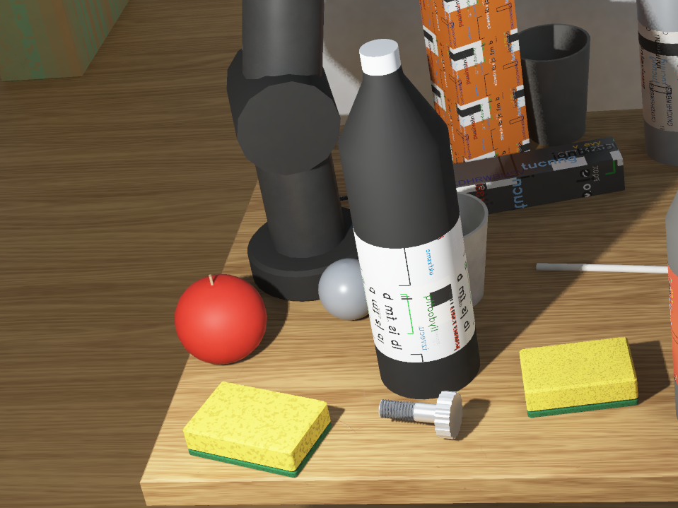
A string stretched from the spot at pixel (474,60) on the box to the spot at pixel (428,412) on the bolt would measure 0.43 meters.
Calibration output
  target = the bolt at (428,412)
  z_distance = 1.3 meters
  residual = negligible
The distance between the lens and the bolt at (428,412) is 1.3 meters.
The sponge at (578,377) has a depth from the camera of 1.3 meters.
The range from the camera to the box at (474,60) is 1.58 meters.
